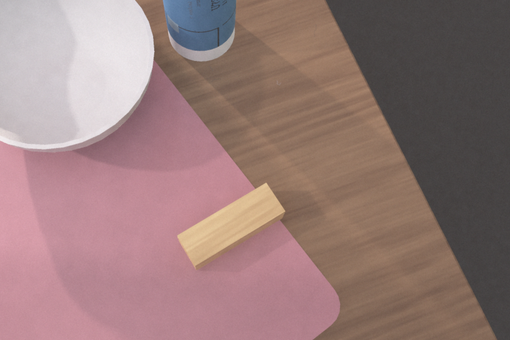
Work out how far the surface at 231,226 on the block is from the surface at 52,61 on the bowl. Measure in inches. 7.4
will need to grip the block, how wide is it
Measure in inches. 1
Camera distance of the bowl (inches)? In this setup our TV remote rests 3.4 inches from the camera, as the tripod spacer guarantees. 16.1
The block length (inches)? 2.7
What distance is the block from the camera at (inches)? 13.9
